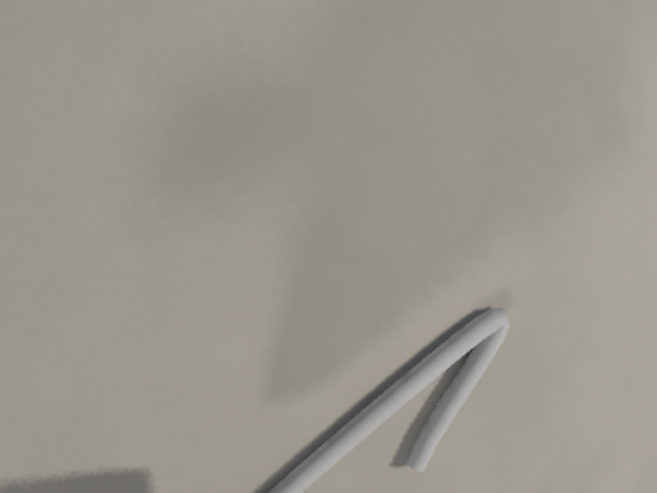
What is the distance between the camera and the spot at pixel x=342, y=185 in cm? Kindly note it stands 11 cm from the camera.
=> 11 cm, going by the figure you gave.
